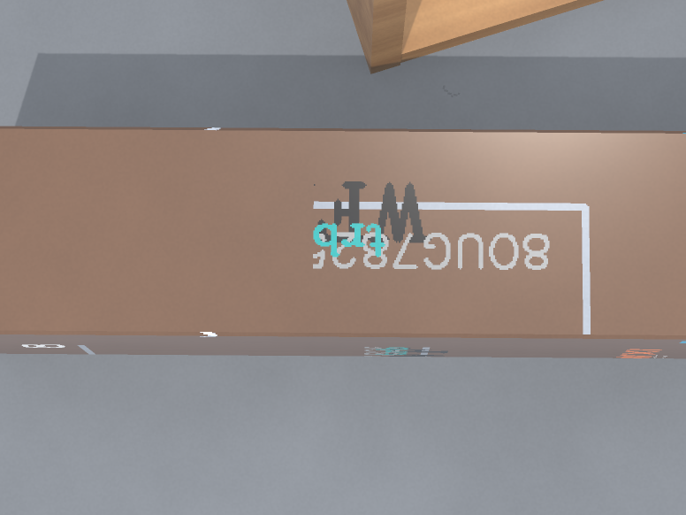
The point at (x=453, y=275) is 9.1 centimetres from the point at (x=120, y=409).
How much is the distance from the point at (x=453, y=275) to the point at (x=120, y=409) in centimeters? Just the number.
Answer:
9.1
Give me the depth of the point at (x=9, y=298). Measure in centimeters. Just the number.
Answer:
39
